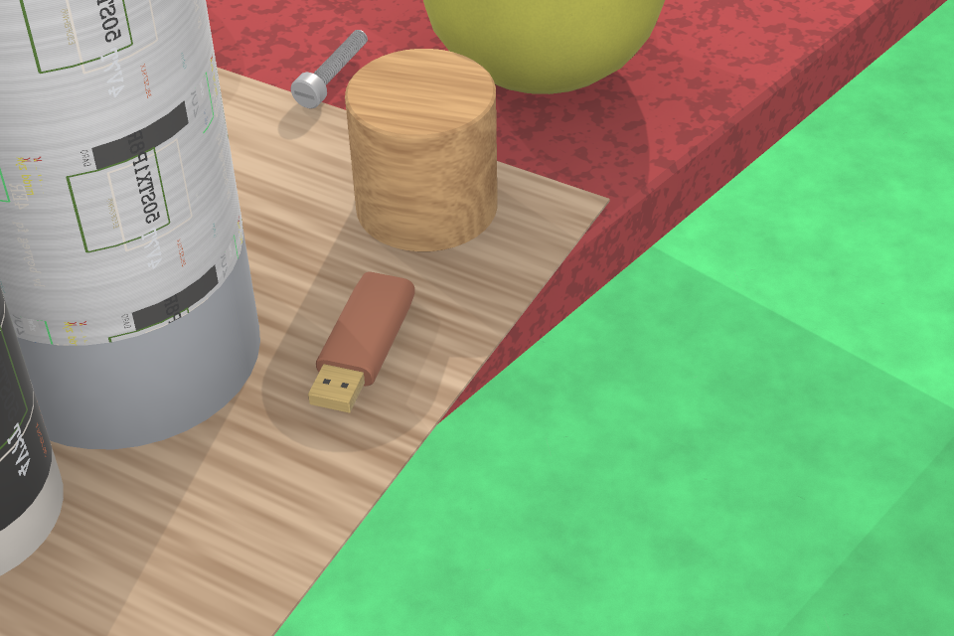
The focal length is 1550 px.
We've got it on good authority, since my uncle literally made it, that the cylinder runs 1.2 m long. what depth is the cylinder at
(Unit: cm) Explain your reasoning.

1.2 m can't be right, so I'll go by the picture.
Physical size ≈ 6.1 cm
Endpoints: (419, 49), (424, 250)
Apparent size = √((424 − 419)² + (250 − 49)²) = 201 px
Distance = focal length × physical size ÷ apparent size = 1550 × 6.1 ÷ 201 = 47.0 cm
